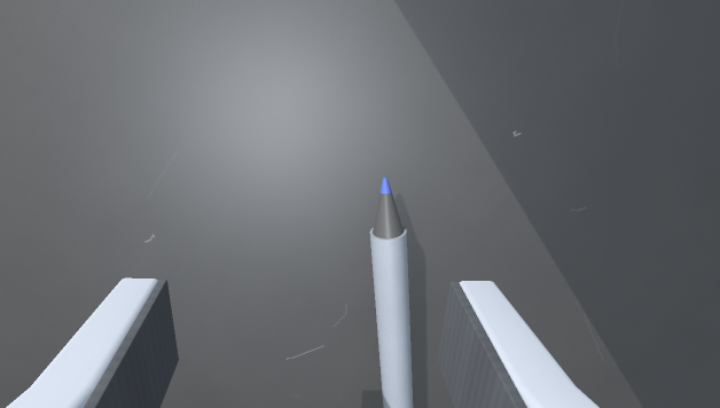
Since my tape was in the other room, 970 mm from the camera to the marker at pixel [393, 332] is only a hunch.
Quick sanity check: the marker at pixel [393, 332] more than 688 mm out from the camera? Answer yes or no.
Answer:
No.
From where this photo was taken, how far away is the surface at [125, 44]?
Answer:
125 mm.
